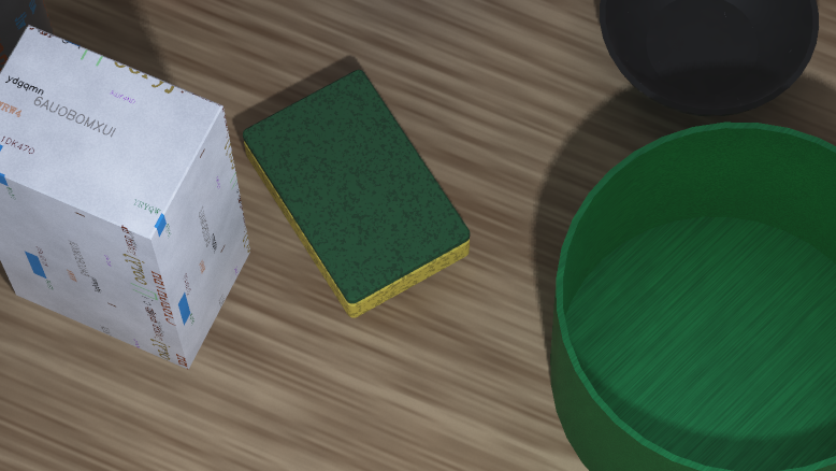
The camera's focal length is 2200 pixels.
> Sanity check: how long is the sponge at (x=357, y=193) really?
About 0.108 metres, I think.
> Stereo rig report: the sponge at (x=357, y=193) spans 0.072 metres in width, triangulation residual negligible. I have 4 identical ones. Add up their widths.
Going by the figure you gave, it's 0.288 metres.
